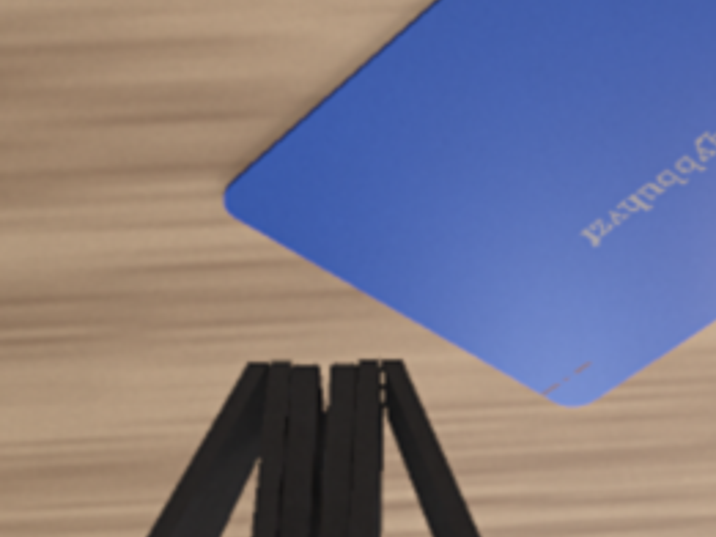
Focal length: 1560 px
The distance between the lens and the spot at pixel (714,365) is 18.1 centimeters.
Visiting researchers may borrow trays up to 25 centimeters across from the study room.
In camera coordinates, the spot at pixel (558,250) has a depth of 16.6 centimeters.
